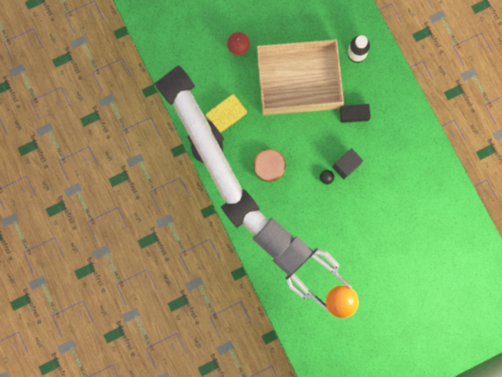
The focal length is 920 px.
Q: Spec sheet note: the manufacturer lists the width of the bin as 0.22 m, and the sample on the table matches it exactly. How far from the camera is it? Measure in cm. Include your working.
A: Physical span ≈ 22.0 cm (given)
Endpoints: (260, 80), (340, 74)
Span in the image = √((340 - 260)² + (80 - 74)²) = 80 px
Distance = focal length × physical span / span in the image = 920 × 22.0 / 80 = 253.0 cm
